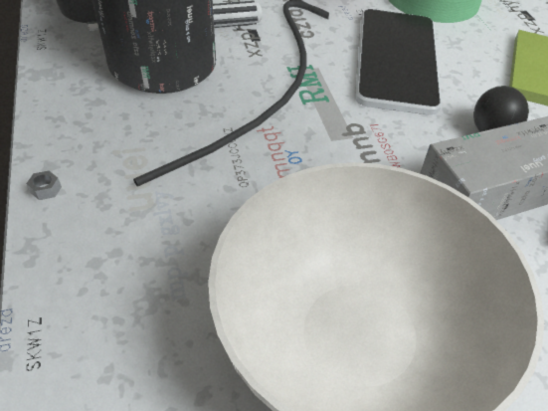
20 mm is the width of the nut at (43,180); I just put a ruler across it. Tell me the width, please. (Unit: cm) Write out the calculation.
Actual span = 2.0 cm (from the question)
Answer: 2.0 cm
